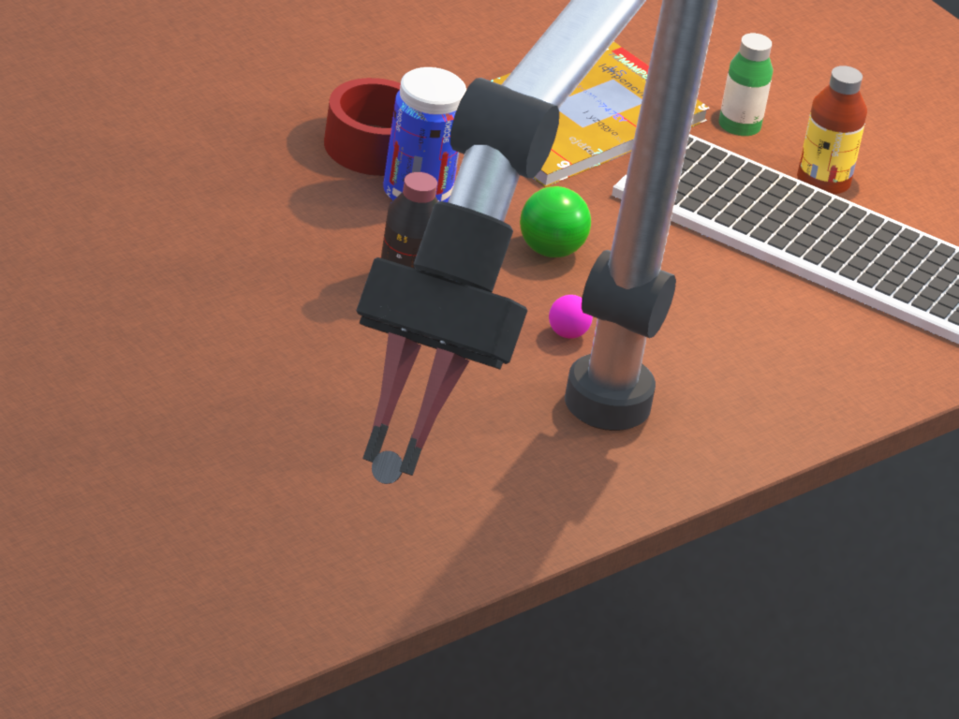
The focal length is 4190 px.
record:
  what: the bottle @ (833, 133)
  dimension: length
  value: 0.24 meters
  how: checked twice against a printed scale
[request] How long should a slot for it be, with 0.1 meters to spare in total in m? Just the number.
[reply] 0.34
